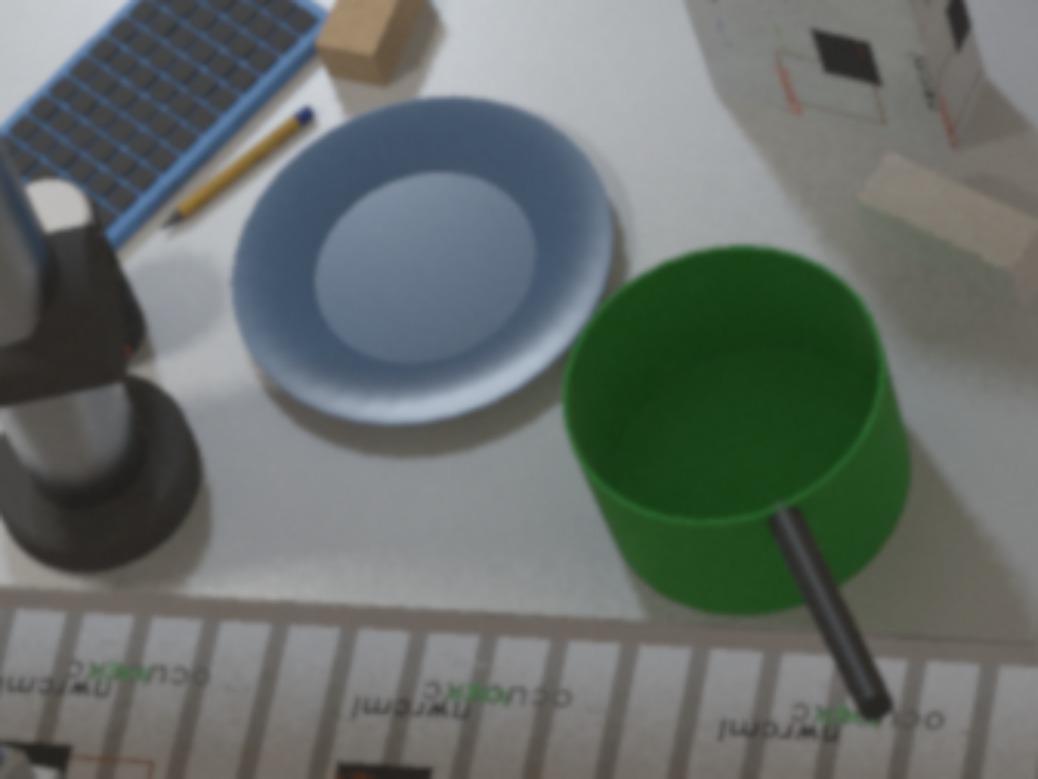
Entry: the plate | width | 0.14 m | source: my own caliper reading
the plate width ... 0.14 m.
